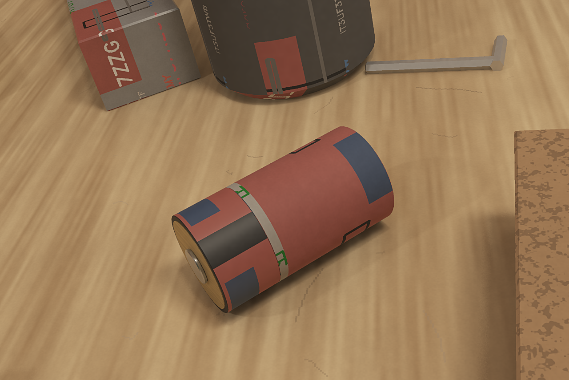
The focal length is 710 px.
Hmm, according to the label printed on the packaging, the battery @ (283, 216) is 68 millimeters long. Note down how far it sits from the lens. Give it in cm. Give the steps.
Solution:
Physical span ≈ 6.8 cm (your figure)
Edge pixels: (191, 269), (379, 159)
Span in the image = sqrt((379 - 191)^2 + (269 - 159)^2) = 218 px
Depth = focal length * physical span / span in the image = 710 * 6.8 / 218 = 22.1 cm
